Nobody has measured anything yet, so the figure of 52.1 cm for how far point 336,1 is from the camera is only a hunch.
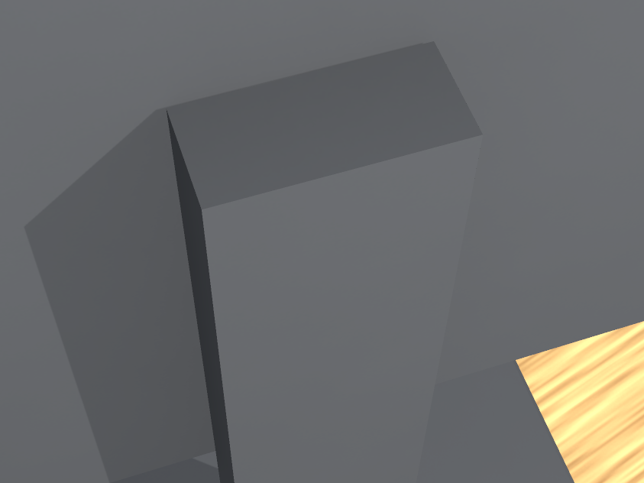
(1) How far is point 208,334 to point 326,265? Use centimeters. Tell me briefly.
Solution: About 4.2 cm.
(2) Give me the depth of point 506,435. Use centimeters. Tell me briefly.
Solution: Roughly 49.3 cm.
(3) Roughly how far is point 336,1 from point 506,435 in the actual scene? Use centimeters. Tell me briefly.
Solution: Somewhere around 29.9 cm.
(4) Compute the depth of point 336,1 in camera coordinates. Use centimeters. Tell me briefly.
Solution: Around 23 cm.
